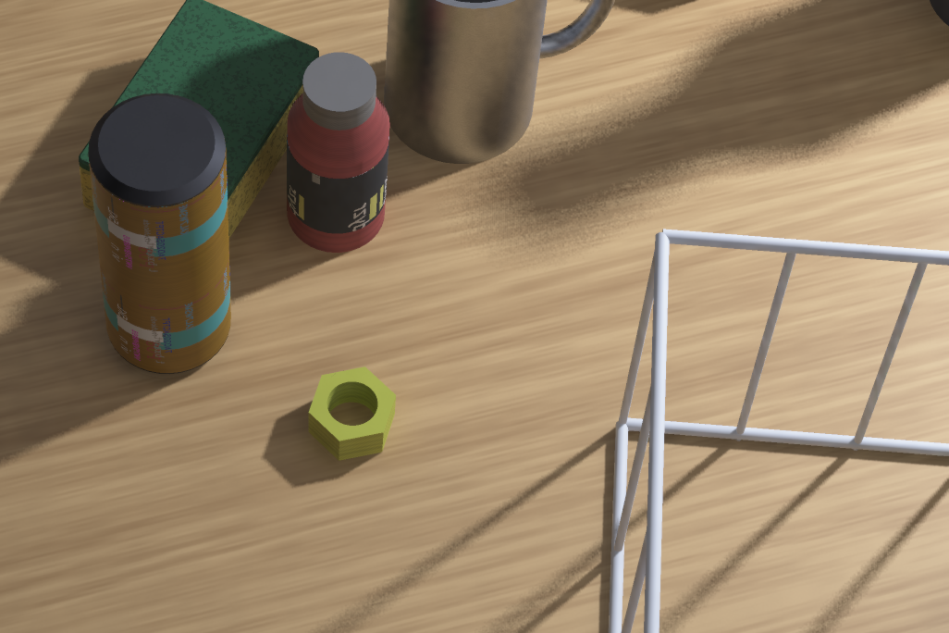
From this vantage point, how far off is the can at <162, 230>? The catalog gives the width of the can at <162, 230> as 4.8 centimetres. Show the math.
Actual span = 4.8 cm (your figure)
Edge pixels: (97, 240), (227, 226)
Span in pixels = sqrt((227 - 97)**2 + (240 - 226)**2) = 131 px
Focal length ~ 2770 px
Depth = focal length * actual span / span in pixels = 2770 * 4.8 / 131 = 101.5 cm
